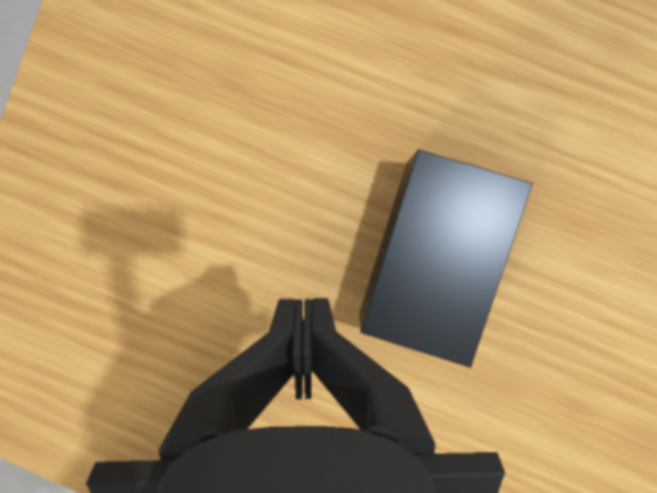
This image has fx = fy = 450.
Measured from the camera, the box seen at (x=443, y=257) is 300 mm away.
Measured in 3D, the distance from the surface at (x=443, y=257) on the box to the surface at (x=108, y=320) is 291 mm.
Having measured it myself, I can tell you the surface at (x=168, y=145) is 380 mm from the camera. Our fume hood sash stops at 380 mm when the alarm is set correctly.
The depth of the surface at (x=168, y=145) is 380 mm.
